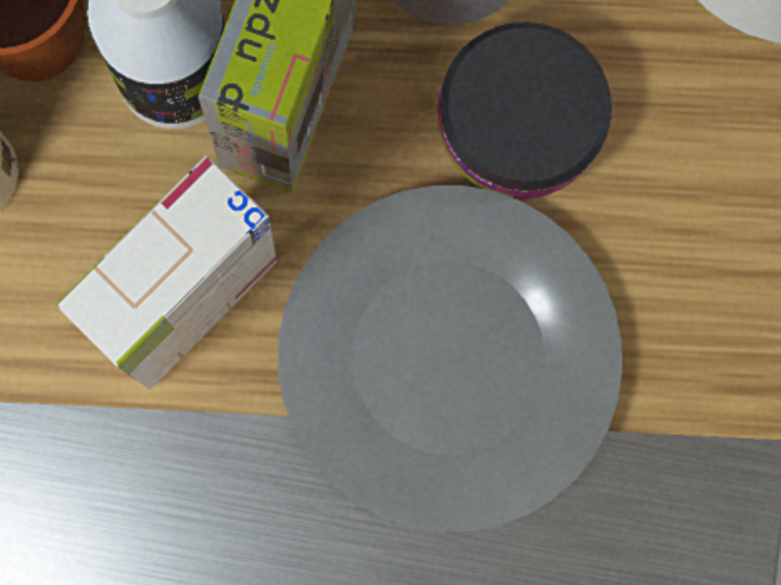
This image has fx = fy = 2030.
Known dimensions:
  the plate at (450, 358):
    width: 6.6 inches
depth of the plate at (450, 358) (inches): 39.5
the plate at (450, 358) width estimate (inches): 6.6
